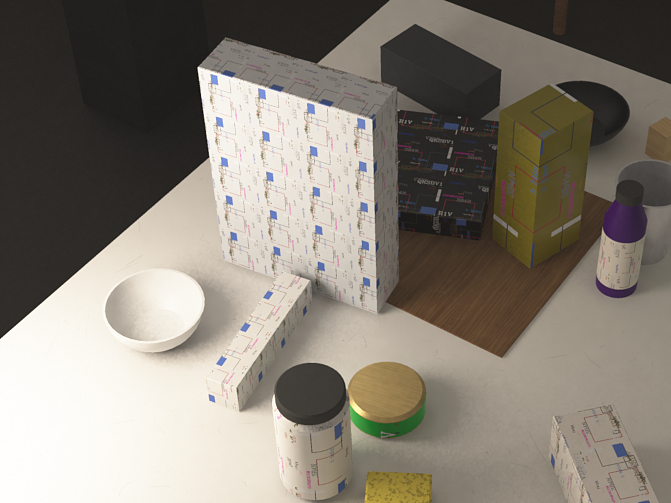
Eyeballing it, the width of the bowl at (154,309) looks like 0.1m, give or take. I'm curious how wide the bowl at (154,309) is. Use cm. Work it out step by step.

Distance ≈ 160.9 cm
Edge pixels: (102, 310), (203, 310)
Span in the image = 203 - 102 = 101 px
Focal length ≈ 1410 px
Actual span = distance * span in the image / focal length = 160.9 * 101 / 1410 = 11.5 cm
